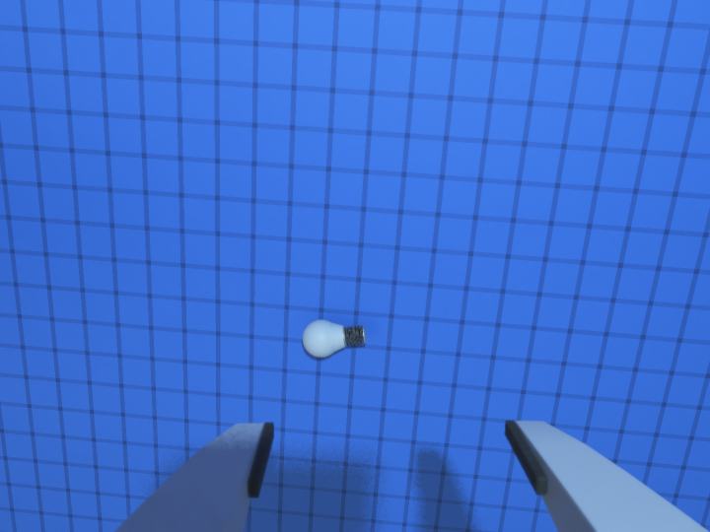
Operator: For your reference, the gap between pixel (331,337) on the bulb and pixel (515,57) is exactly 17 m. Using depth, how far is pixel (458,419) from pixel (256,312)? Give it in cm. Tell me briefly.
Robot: 13.7 cm or so.
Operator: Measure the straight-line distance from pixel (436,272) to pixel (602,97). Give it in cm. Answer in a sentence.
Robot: It's about 12.3 cm.
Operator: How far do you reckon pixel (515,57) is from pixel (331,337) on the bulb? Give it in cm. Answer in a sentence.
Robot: That 17 m doesn't fit this picture. I'd estimate 17.4 cm.
